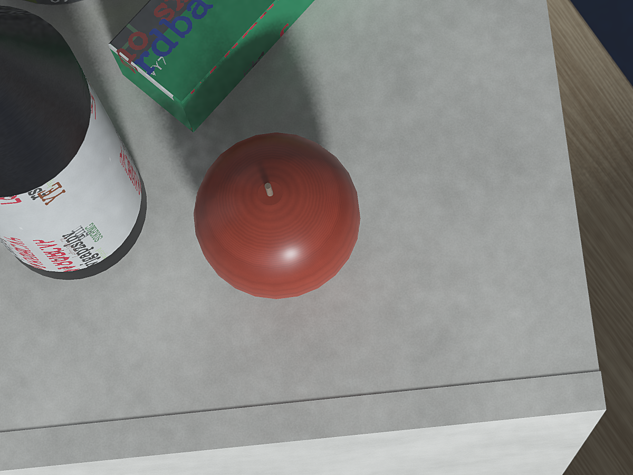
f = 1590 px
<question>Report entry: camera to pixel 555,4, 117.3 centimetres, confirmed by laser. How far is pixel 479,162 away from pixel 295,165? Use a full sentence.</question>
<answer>Between pixel 479,162 and pixel 295,165, the distance is 9 centimetres.</answer>
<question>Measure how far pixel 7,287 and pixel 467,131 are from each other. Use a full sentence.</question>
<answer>Taking depth into account, pixel 7,287 and pixel 467,131 are 19.2 centimetres apart.</answer>
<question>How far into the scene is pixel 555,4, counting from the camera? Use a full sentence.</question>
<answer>The camera is separated from pixel 555,4 by 117.3 centimetres.</answer>
